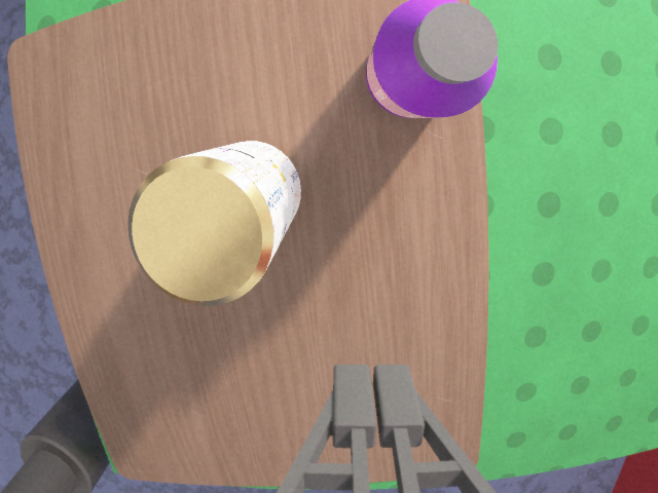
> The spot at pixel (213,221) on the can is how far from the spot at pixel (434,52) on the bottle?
Around 11 centimetres, point to point.
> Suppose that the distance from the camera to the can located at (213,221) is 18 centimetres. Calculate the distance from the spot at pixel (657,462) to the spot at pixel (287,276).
I get 150 centimetres.
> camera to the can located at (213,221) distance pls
That's 18 centimetres.
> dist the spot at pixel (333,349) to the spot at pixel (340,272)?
I get 6 centimetres.
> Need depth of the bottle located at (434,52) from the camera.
15 centimetres from the camera.
